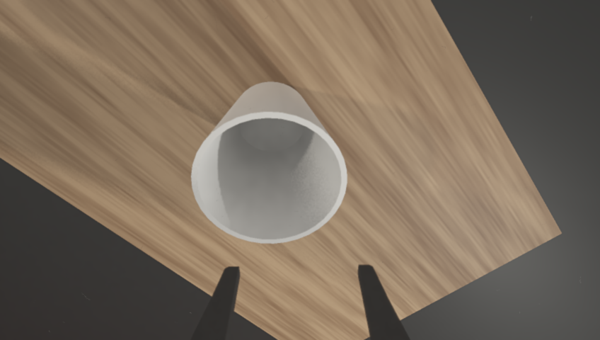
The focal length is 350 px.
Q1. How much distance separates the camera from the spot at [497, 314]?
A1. roughly 40 centimeters

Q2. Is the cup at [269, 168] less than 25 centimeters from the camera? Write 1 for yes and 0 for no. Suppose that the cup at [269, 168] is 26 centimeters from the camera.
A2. 0

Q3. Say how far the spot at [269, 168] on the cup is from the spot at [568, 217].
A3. roughly 30 centimeters

